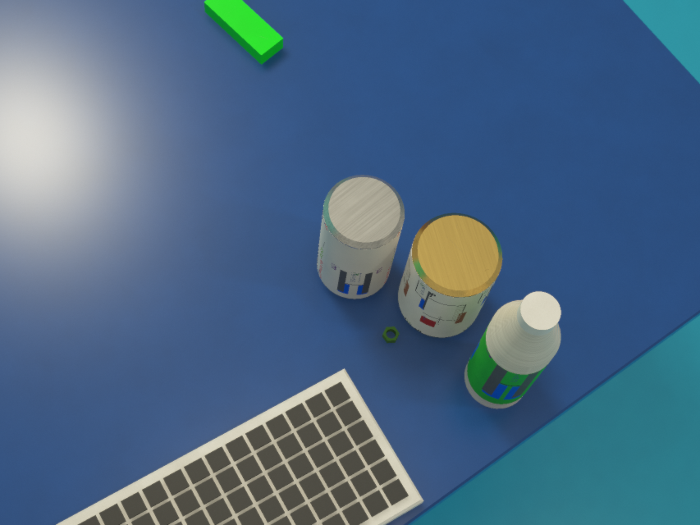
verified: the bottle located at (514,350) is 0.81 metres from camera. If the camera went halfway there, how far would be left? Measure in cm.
40.5

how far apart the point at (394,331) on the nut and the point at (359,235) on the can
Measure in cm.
12.3

